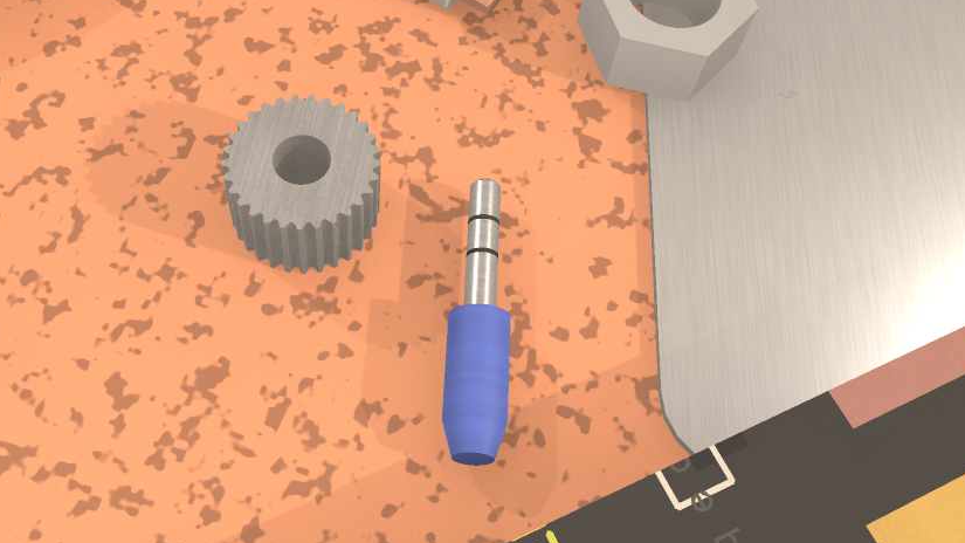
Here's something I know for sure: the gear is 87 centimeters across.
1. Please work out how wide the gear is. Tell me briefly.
It looks closer to 3 centimeters, so I'd double-check that 87 centimeters.
